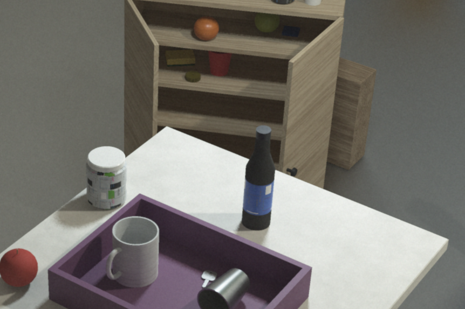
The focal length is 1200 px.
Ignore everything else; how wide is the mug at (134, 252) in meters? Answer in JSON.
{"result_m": 0.09}
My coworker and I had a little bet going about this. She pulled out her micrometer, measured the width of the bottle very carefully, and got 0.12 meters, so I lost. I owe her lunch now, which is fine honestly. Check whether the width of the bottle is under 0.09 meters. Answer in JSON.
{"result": false}
